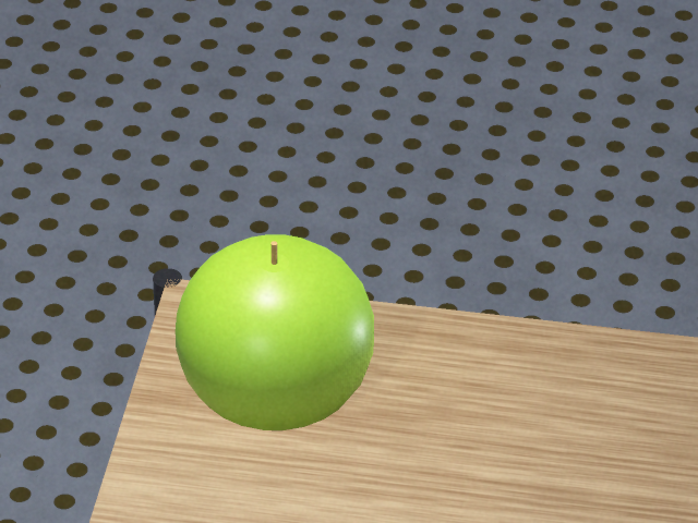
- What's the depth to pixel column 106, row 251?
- It's roughly 326.2 centimeters from the lens.
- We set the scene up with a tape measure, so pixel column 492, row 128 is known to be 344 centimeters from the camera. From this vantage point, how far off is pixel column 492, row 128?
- The answer is 344 centimeters.
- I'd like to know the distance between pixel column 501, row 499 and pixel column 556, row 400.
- 6.3 centimeters
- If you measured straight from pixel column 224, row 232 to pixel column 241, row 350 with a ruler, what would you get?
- 215.9 centimeters
